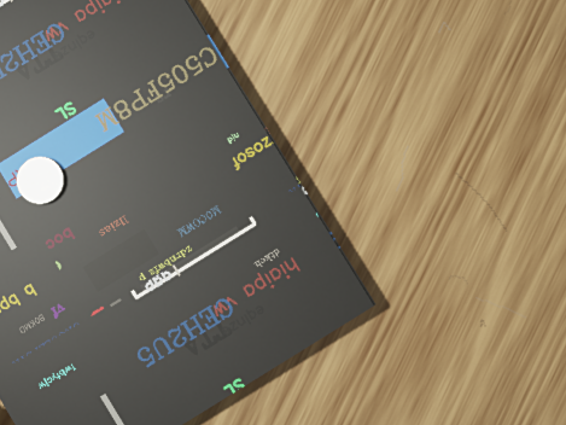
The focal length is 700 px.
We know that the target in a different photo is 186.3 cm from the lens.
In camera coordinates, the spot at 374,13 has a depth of 29.5 cm.
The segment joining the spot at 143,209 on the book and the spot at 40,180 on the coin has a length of 4.3 cm.
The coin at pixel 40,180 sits 28.9 cm from the camera.
